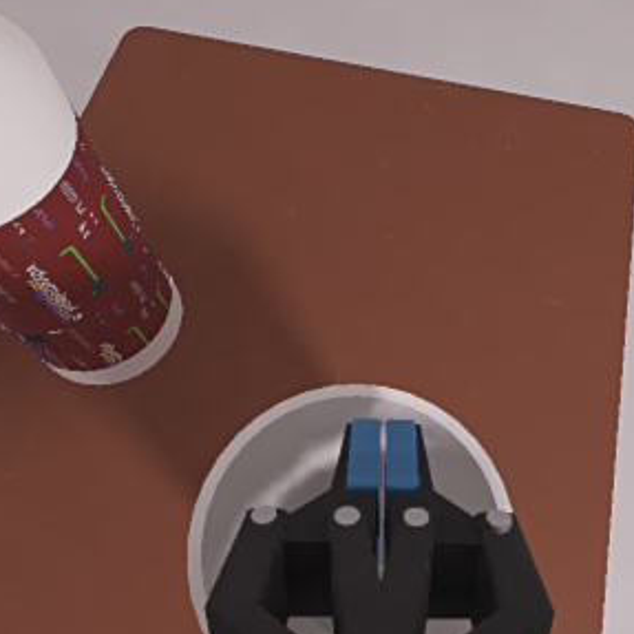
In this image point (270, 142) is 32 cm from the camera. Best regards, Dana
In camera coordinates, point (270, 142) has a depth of 32 cm.
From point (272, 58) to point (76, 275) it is 18.7 cm.
